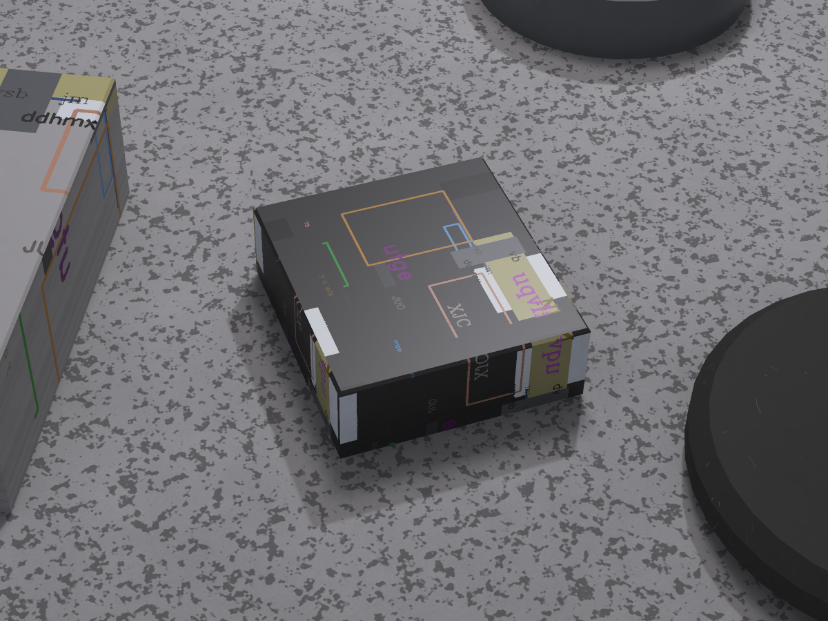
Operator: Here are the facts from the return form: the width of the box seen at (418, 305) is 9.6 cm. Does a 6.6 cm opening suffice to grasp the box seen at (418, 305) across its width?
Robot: No.
